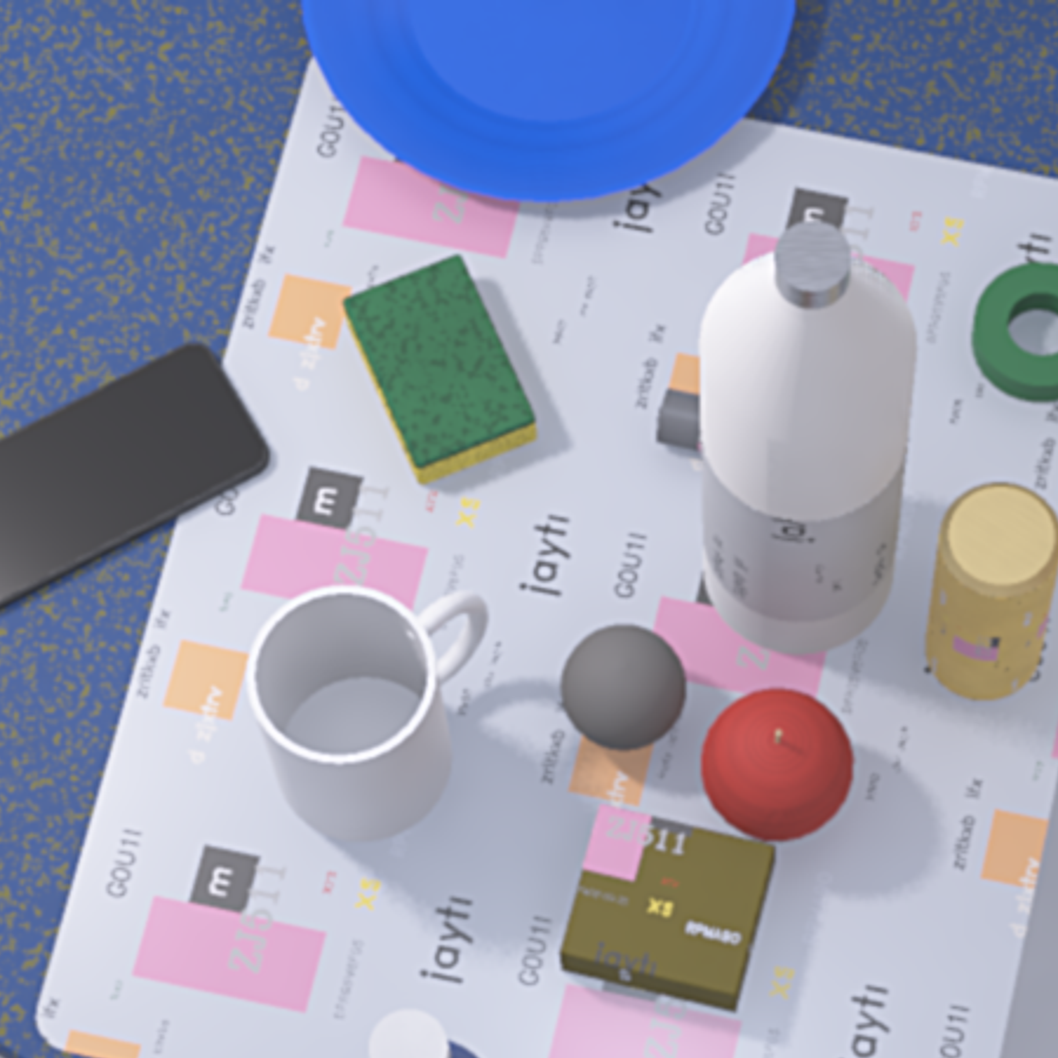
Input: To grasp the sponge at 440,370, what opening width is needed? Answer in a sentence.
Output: The sponge at 440,370 measures 0.06 metres across.
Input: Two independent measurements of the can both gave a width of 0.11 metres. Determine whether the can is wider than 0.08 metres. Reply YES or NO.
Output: YES
